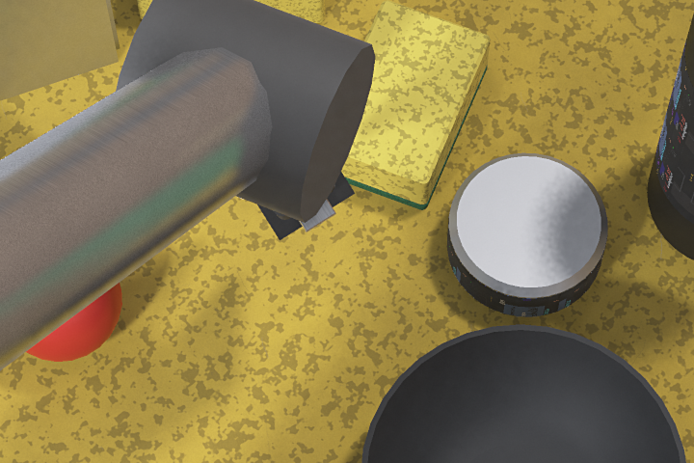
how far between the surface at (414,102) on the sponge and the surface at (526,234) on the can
approx 0.098 m
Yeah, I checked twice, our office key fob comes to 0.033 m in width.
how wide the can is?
I'd say 0.084 m.
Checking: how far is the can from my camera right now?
1.143 m or so.
